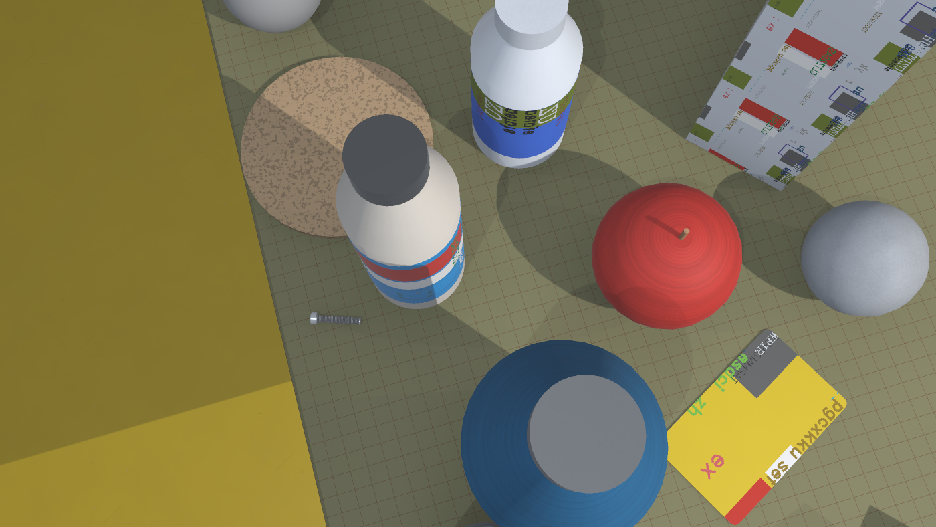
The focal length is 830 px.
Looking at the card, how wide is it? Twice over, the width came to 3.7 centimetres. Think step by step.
True size ~ 3.7 cm (as stated)
Answer: 3.7 cm
